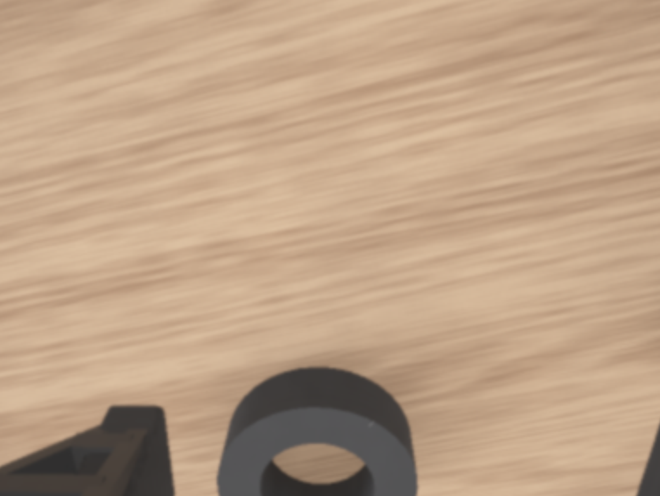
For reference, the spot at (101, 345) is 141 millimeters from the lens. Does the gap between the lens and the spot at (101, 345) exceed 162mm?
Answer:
No
